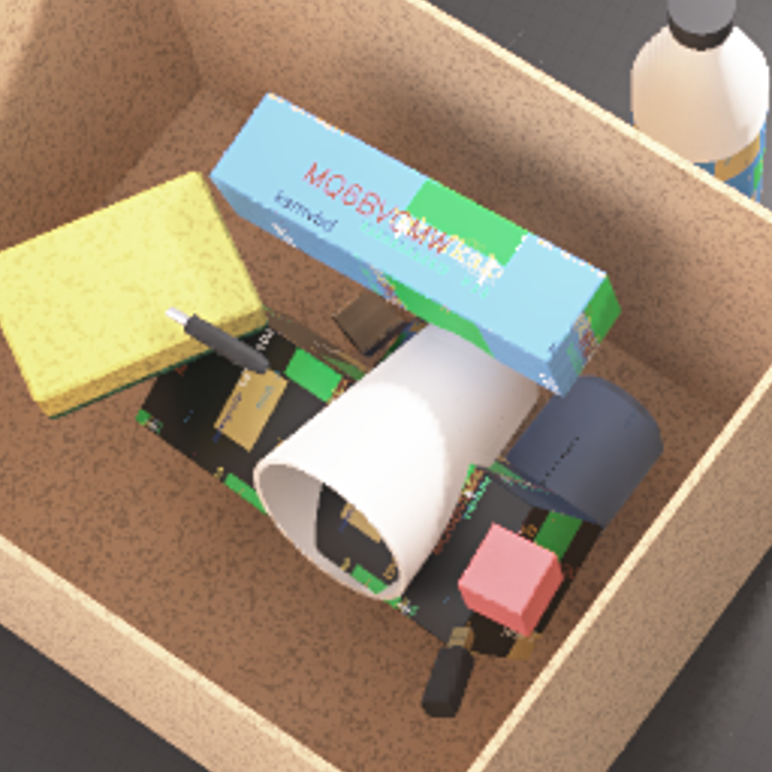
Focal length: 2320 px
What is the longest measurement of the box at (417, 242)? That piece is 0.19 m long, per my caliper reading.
0.19 m.
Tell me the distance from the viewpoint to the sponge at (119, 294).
1.05 m.
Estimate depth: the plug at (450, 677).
1 m.
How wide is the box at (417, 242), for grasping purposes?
0.06 m.
